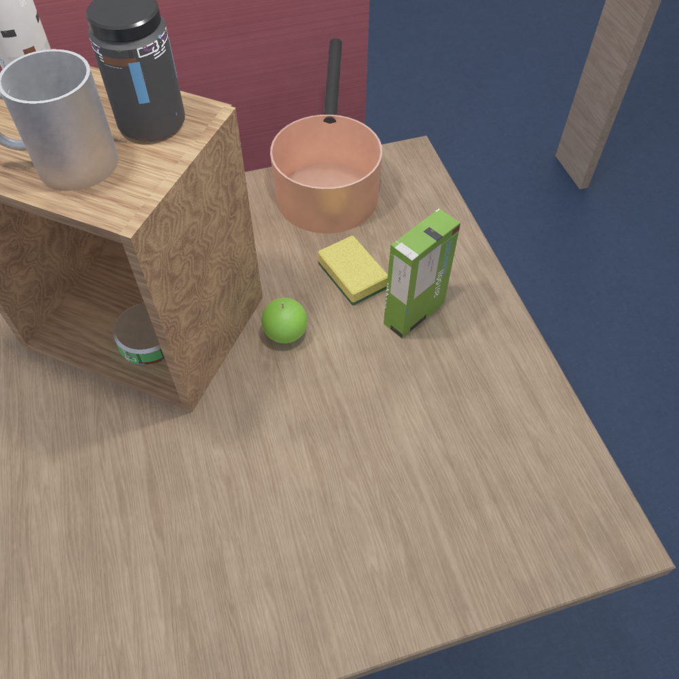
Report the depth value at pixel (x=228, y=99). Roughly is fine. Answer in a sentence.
Pixel (x=228, y=99) has a depth from the camera of 146 centimeters.
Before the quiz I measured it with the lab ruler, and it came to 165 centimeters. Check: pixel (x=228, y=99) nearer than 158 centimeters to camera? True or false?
false
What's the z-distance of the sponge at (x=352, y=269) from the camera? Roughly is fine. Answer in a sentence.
In camera coordinates, the sponge at (x=352, y=269) has a depth of 114 centimeters.
